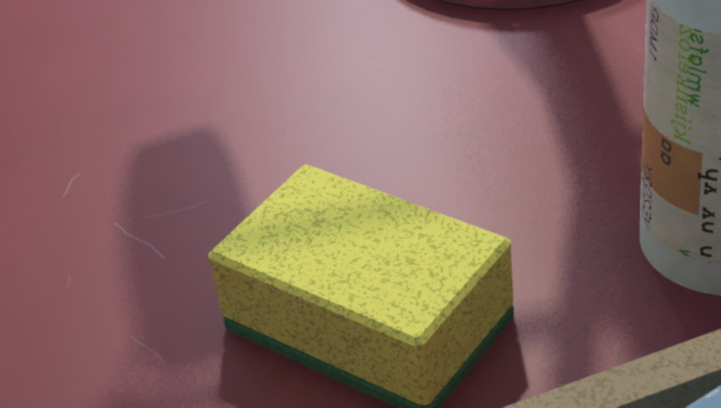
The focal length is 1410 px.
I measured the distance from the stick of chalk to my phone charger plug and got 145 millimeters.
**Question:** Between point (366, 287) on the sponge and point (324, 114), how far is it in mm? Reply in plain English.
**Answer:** My estimate is 156 millimeters.

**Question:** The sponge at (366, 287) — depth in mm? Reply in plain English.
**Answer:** 462 millimeters or so.

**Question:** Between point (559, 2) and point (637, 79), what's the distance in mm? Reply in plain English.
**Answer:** They're about 66 millimeters apart.

